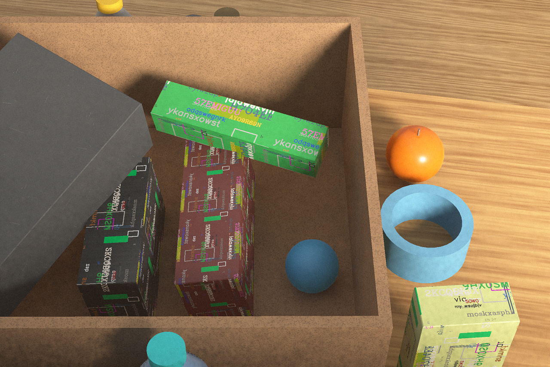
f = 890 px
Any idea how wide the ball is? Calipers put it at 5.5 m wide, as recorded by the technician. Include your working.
5.5 m can't be right, so I'll go by the picture.
Depth ≈ 92.5 cm
Edges: (285, 266), (338, 266)
Span in pixels = 338 - 285 = 53 px
Real span = depth · span in pixels / focal length = 92.5 · 53 / 890 = 5.5 cm
